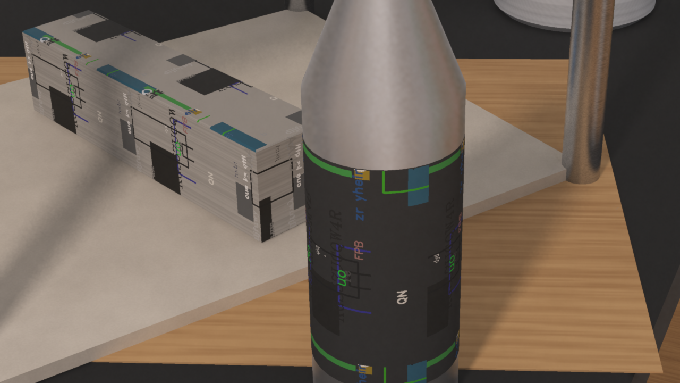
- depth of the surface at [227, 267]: 52.8 cm
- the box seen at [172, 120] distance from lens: 56 cm
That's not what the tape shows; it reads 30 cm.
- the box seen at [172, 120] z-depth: 30 cm
